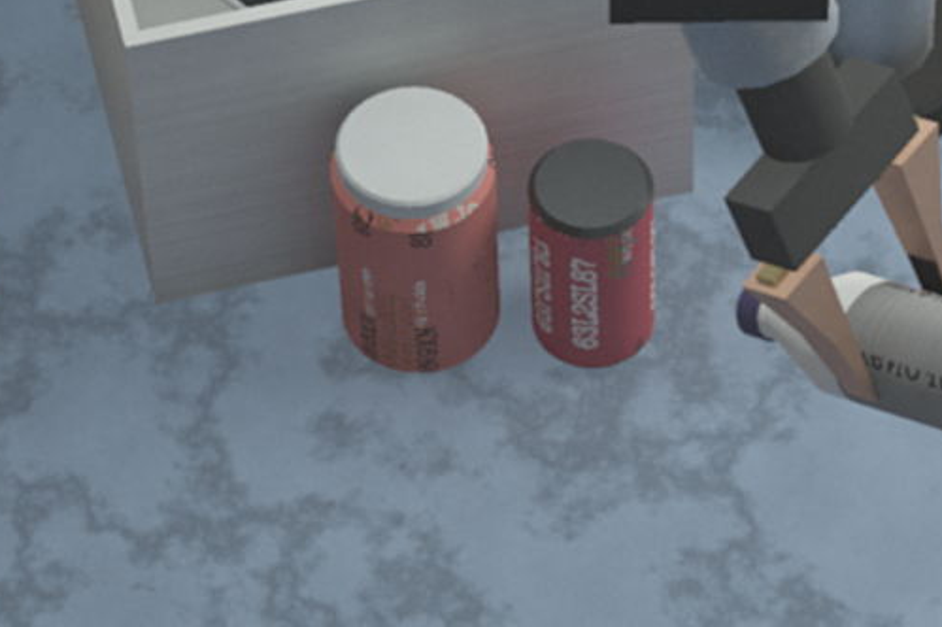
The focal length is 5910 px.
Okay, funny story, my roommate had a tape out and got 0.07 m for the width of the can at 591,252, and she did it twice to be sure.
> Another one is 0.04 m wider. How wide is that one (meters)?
0.11 m.
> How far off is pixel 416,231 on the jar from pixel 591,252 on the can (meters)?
0.1 m.
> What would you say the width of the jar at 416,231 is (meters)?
0.09 m.
